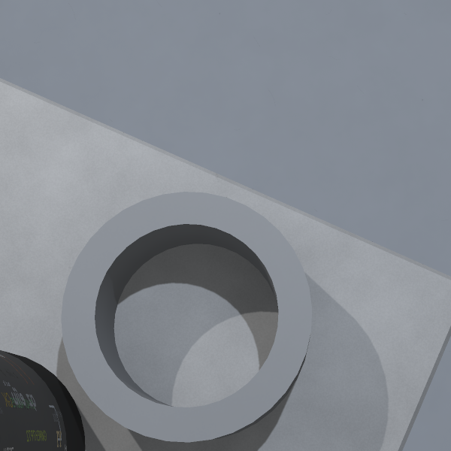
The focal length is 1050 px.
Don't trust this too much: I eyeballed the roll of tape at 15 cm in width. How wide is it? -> About 10.3 cm
